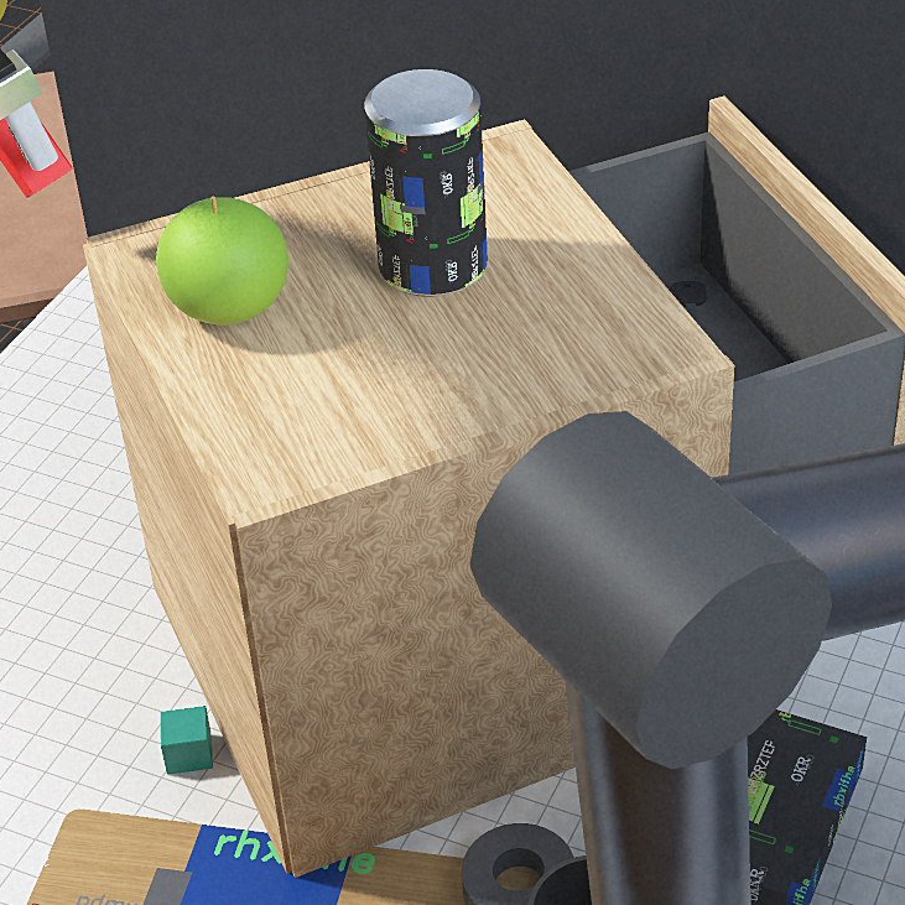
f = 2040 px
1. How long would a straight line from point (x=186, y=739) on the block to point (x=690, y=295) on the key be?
0.463 m or so.
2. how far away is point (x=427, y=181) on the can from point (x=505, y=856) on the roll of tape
I'd say 0.423 m.
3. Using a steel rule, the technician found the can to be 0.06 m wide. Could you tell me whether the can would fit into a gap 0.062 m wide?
Yes
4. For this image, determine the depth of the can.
It's 1.088 m away.
